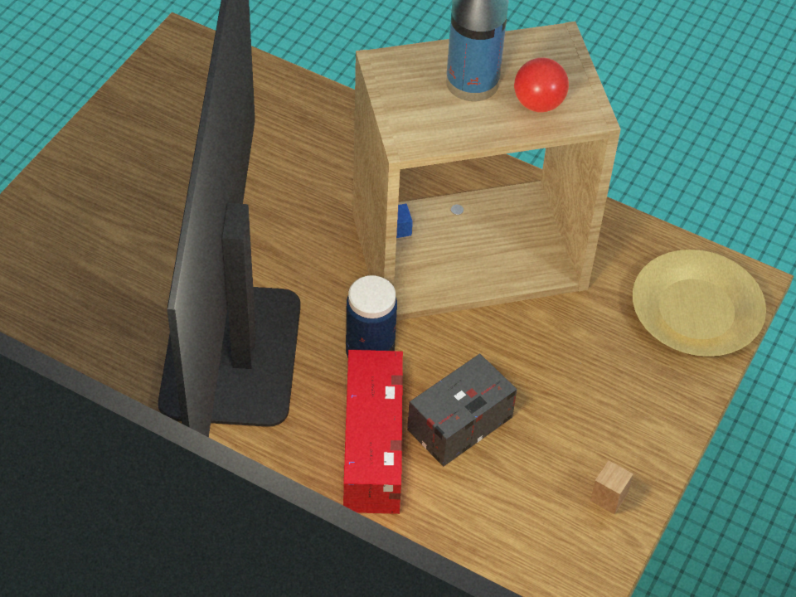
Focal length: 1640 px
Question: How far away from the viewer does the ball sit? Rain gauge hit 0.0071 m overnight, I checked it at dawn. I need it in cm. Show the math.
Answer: True size ≈ 6.4 cm
Opposite edges: (522, 66), (560, 103)
Apparent size = √((560 - 522)² + (103 - 66)²) = 53 px
Depth = focal length × true size / apparent size = 1640 × 6.4 / 53 = 198.0 cm
